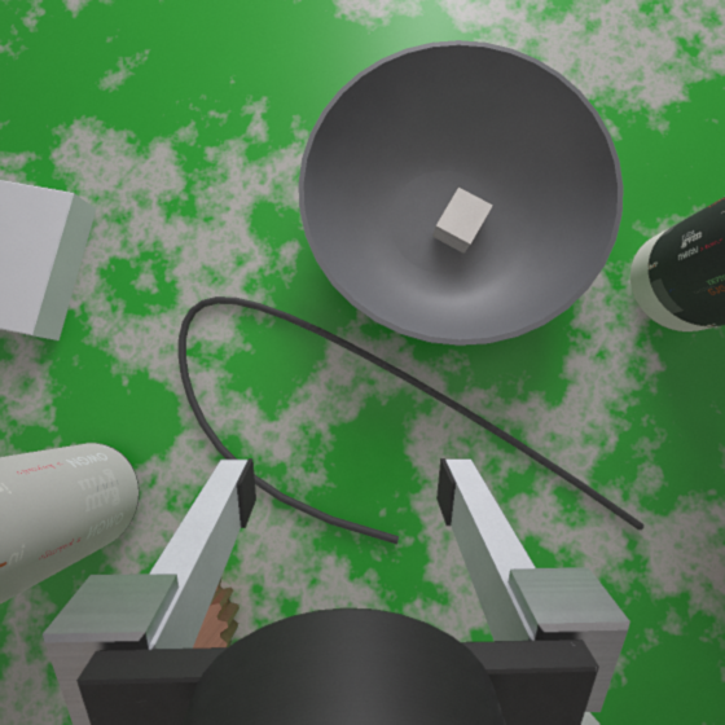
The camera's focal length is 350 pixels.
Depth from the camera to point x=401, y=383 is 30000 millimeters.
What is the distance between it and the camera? I think there's been a mix-up: it looks like 229 millimeters, not 30000 millimeters.
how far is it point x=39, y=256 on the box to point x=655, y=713 About 471 millimeters
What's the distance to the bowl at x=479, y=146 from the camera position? About 236 millimeters
